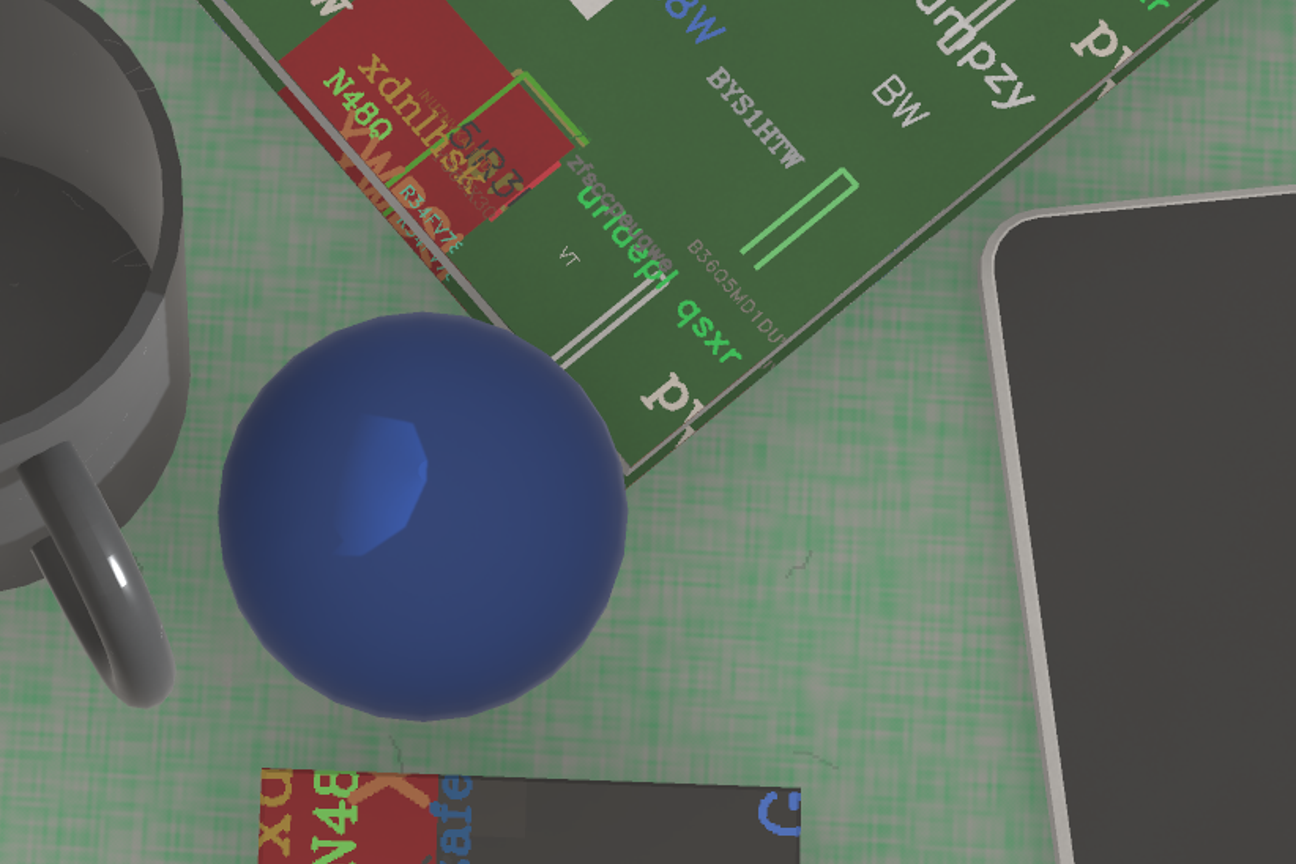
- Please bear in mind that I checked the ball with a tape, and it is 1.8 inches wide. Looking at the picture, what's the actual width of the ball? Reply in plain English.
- 1.8 inches wide.
